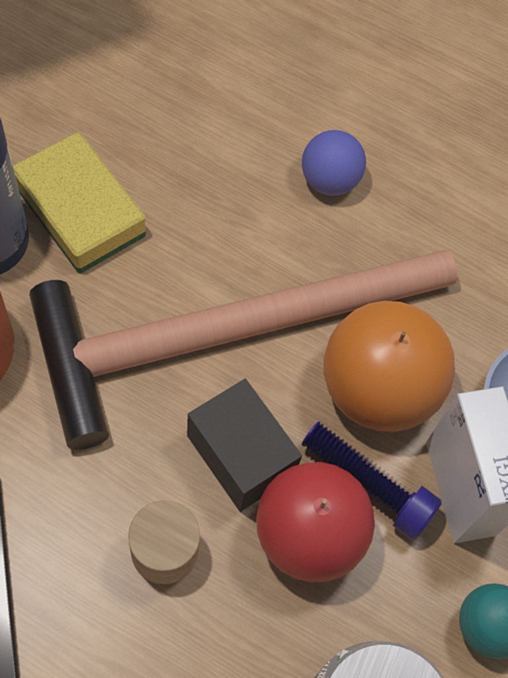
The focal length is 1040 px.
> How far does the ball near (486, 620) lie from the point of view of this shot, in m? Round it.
0.59
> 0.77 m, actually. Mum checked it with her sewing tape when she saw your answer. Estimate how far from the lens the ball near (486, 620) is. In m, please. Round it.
0.77
